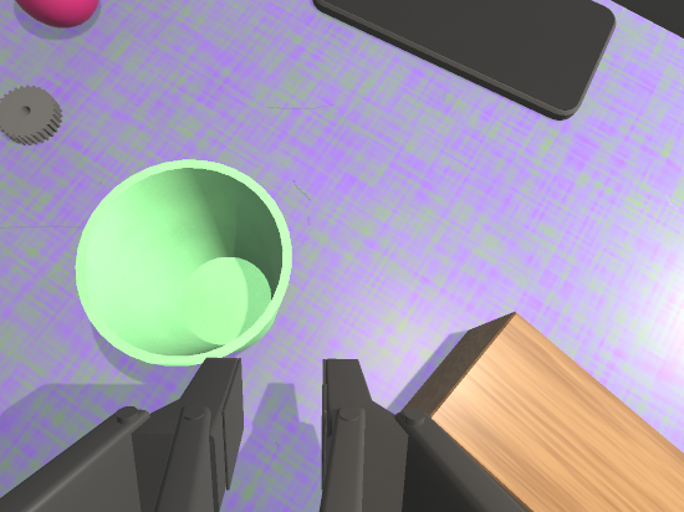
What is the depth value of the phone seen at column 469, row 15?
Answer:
276 mm.
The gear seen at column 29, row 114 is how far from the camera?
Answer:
247 mm.
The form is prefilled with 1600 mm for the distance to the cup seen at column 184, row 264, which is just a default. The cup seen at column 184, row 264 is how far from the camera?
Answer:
223 mm.
